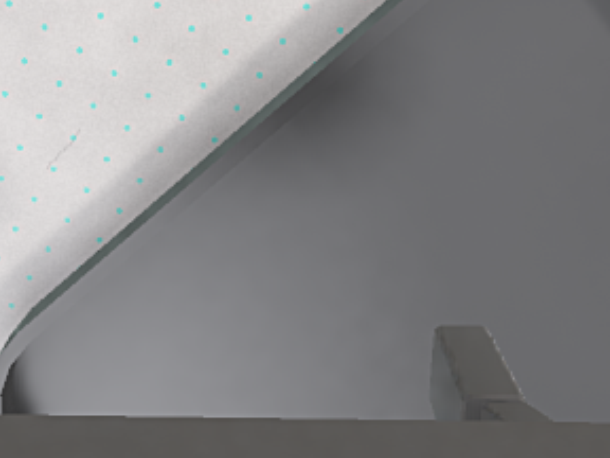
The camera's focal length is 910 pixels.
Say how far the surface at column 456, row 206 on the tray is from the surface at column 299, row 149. ~4.6 cm
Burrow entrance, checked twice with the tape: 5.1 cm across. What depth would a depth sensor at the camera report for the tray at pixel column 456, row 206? ~25.1 cm
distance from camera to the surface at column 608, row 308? ~26.4 cm
